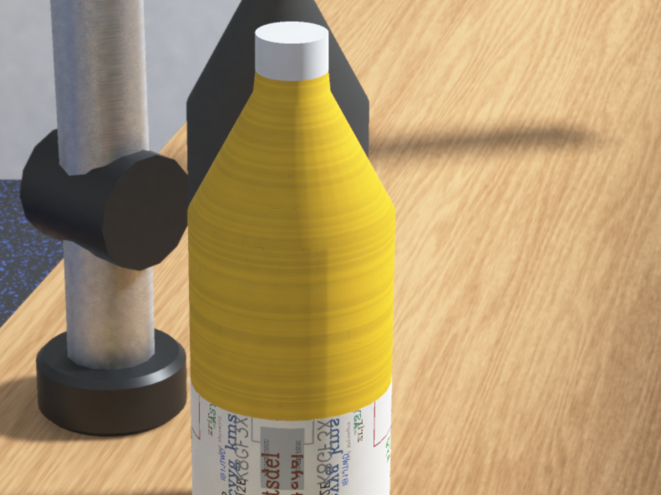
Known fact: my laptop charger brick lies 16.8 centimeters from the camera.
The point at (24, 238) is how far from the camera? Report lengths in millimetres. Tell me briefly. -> Around 3981mm.
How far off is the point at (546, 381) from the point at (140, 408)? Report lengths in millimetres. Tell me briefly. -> Roughly 246mm.
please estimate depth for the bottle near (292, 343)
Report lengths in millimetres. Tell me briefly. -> Somewhere near 940mm.
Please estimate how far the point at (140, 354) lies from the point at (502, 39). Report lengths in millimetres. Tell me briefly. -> Estimated: 771mm.
